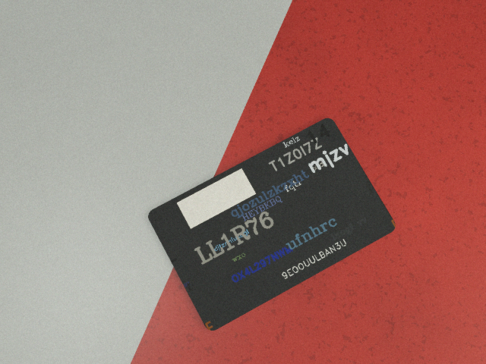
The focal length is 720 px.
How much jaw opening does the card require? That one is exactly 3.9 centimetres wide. 3.9 centimetres
